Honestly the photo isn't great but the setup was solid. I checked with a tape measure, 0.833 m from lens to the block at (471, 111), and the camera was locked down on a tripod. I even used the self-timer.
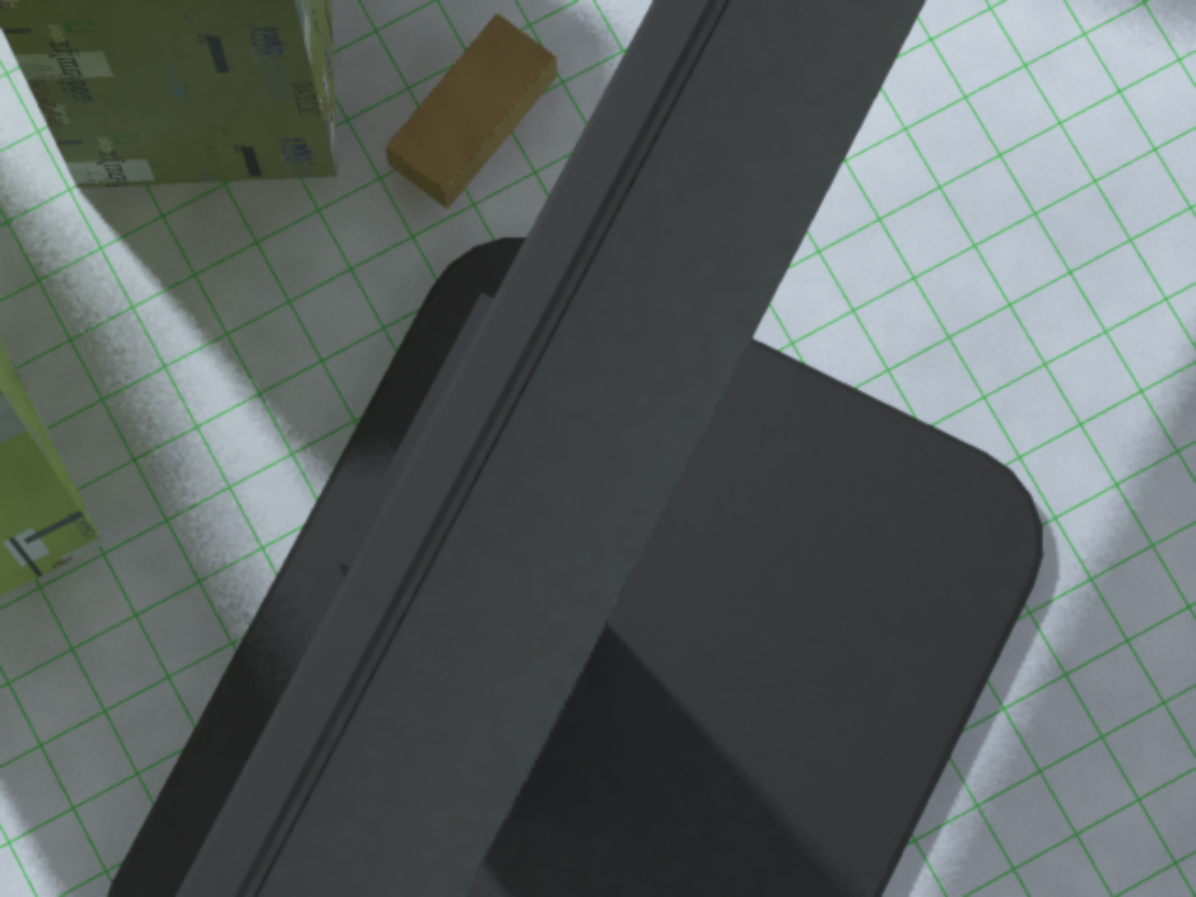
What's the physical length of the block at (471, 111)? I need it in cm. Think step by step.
Depth = 83.3 cm (as stated)
Edges: (412, 182), (532, 38)
Span in the image = sqrt((532 - 412)^2 + (182 - 38)^2) = 187 px
Focal length: about 3750 px
Actual span = depth * span in the image / focal length = 83.3 * 187 / 3750 = 4.2 cm
